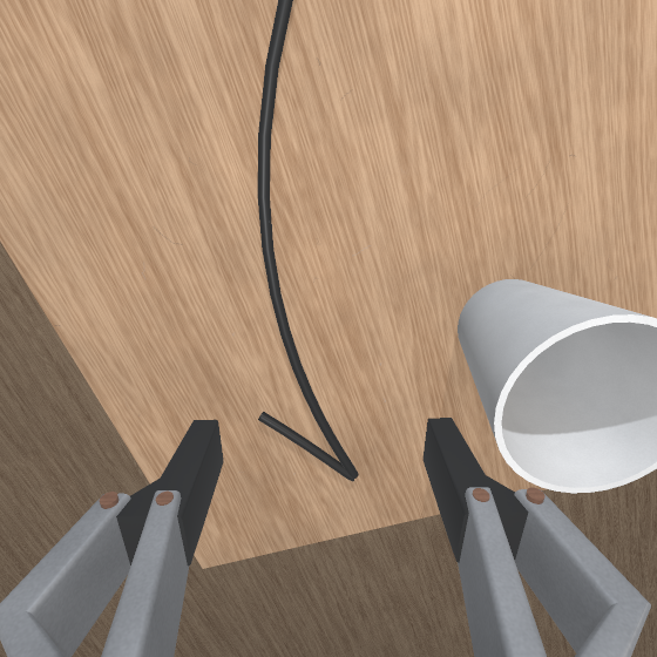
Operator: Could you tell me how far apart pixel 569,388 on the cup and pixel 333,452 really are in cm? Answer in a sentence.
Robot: The segment joining pixel 569,388 on the cup and pixel 333,452 has a length of 15.5 centimeters.
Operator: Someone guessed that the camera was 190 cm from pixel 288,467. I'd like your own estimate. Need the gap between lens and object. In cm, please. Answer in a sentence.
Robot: The camera is separated from pixel 288,467 by 29.6 centimeters.
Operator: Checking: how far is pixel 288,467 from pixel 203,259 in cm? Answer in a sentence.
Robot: From pixel 288,467 to pixel 203,259 it is 15.9 centimeters.
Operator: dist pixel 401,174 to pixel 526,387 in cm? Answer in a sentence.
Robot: The Euclidean distance from pixel 401,174 to pixel 526,387 measures 14.1 centimeters.
